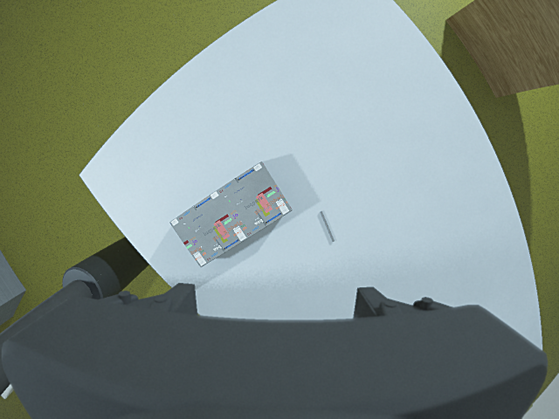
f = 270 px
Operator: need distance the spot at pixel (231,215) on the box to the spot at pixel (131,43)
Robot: 112.3 centimetres
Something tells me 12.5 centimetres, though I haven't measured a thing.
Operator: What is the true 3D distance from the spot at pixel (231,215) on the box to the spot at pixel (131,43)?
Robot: 112.3 centimetres
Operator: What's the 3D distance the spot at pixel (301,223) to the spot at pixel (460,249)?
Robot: 30.2 centimetres
